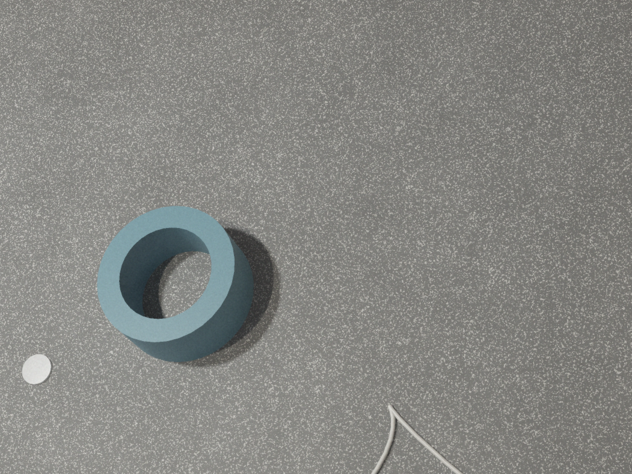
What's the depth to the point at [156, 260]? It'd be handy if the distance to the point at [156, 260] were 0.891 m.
~1.106 m
